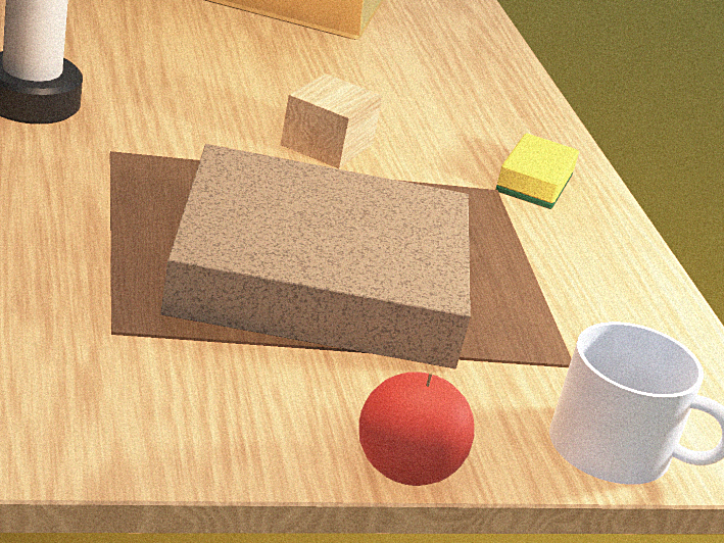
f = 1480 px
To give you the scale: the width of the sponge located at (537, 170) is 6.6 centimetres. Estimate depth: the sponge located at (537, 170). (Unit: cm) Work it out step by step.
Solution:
Real span = 6.6 cm (given)
Endpoints: (505, 160), (567, 180)
Span in pixels = √((567 - 505)² + (180 - 160)²) = 65 px
Depth = focal length · real span / span in pixels = 1480 · 6.6 / 65 = 150.3 cm
